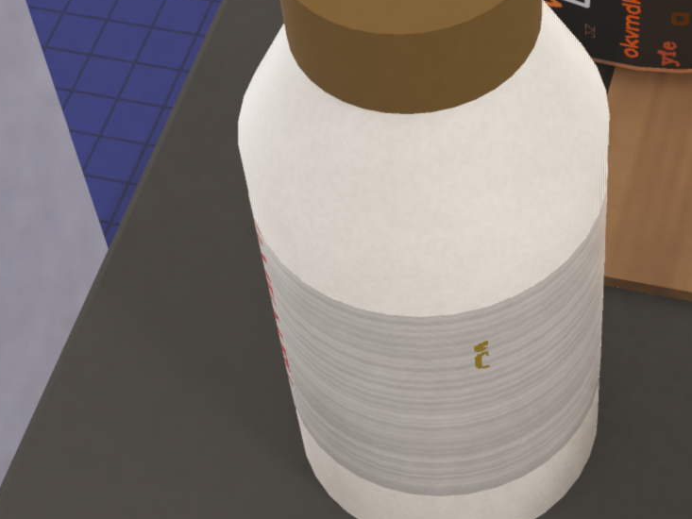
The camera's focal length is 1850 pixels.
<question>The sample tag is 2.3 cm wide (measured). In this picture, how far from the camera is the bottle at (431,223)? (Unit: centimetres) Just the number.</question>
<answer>21.4</answer>
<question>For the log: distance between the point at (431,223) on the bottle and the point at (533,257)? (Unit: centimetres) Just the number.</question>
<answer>1.5</answer>
